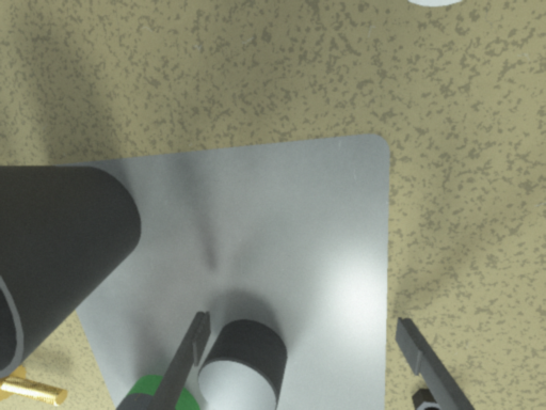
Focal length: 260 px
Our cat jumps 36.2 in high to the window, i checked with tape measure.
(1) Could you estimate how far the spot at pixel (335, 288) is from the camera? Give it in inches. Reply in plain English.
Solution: I'd say 5.7 in.
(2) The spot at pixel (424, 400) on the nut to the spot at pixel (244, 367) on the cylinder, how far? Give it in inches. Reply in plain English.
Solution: ~4.1 in
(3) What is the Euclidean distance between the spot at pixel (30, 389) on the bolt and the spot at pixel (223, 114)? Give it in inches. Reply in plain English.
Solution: I'd say 11.8 in.
